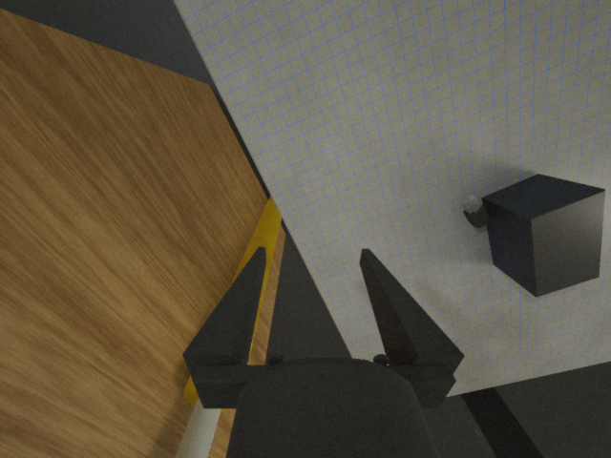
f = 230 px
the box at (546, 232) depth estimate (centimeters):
19.1
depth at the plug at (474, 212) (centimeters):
23.2
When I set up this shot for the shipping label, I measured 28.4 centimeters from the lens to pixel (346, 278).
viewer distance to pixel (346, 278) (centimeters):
28.4
